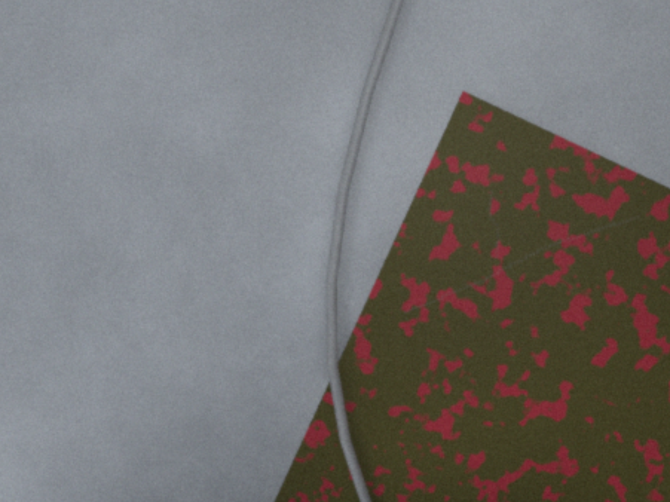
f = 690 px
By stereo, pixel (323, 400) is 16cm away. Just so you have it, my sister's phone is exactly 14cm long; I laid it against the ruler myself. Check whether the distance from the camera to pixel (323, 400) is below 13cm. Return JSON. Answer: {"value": false}
